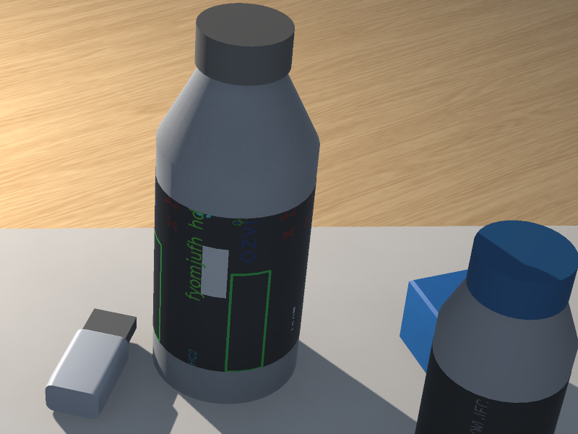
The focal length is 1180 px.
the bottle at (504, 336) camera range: 333 mm.
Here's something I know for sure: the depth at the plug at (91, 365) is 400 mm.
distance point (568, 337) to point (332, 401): 104 mm.
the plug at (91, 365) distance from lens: 400 mm.
